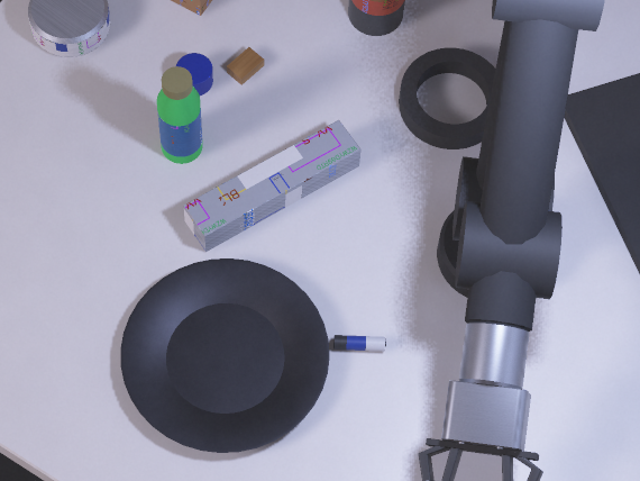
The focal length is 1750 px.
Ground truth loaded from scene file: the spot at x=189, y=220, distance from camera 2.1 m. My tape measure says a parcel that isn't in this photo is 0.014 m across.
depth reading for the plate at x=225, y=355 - 2 m
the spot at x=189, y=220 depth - 2.1 m
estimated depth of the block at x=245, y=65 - 2.2 m
